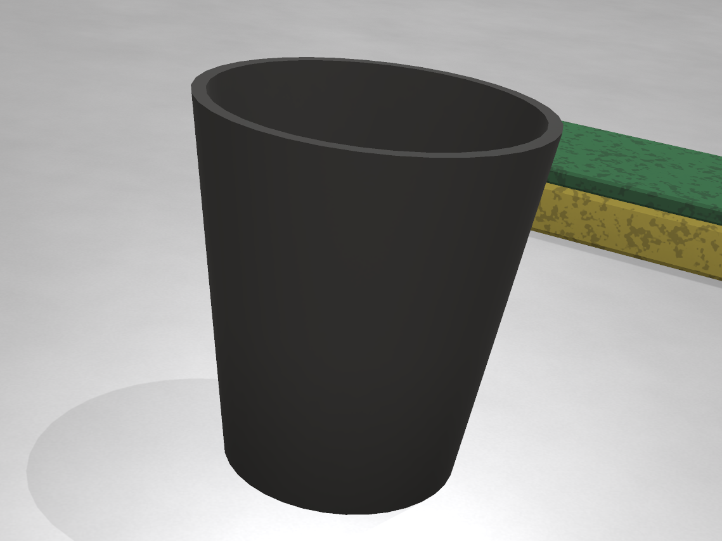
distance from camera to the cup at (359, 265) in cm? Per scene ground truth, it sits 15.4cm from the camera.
It's 15.4cm, as stated.
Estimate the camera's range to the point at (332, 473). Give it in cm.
17.2cm.
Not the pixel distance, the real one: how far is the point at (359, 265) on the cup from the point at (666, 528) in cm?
Straight line: 7cm.
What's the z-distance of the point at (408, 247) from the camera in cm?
That's 15.3cm.
